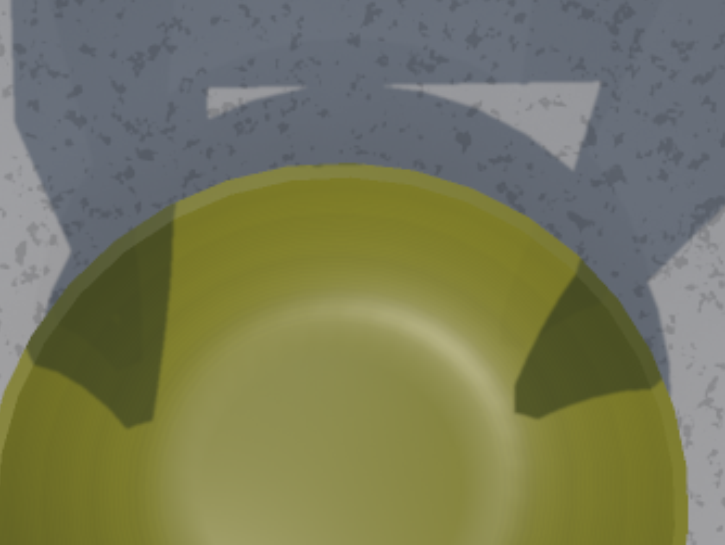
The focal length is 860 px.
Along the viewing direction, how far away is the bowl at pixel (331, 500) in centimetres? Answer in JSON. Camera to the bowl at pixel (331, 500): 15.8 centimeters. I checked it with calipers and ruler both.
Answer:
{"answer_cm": 15.8}
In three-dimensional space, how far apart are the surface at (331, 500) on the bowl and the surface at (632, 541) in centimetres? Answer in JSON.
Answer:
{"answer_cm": 5.3}
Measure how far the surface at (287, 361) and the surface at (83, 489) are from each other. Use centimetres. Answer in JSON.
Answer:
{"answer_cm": 4.3}
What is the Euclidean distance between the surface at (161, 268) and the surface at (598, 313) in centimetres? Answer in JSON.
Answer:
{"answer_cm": 7.3}
